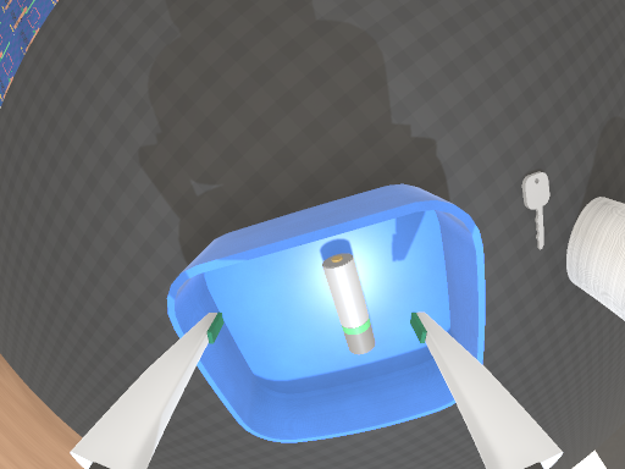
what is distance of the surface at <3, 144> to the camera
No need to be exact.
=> around 0.15 m
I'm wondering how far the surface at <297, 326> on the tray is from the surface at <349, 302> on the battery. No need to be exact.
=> around 0.05 m
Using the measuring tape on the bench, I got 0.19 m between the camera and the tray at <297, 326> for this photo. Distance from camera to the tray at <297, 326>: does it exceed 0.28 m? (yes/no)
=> no
